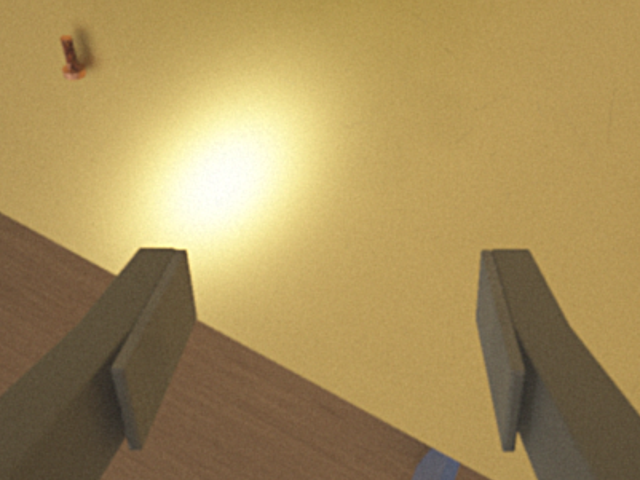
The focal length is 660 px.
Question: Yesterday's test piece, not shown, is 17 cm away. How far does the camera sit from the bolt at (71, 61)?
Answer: About 35.6 cm

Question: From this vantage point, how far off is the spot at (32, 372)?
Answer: About 10.6 cm

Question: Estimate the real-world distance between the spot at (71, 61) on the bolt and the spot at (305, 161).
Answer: About 13.4 cm

